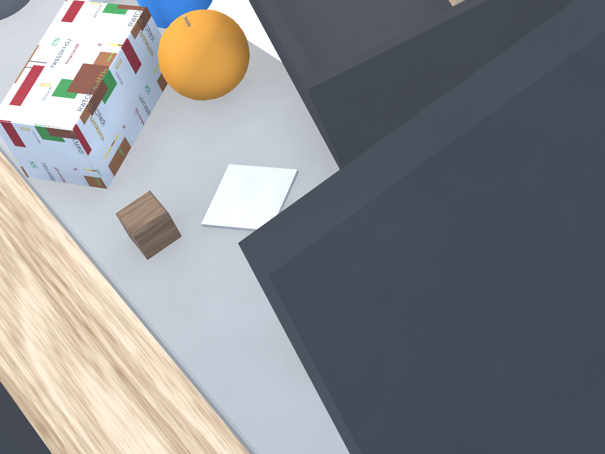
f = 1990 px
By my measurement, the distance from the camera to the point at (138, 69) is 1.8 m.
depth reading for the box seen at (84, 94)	1.7 m
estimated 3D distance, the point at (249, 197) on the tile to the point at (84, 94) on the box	0.2 m
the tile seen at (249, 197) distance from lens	1.7 m
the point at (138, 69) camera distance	1.8 m
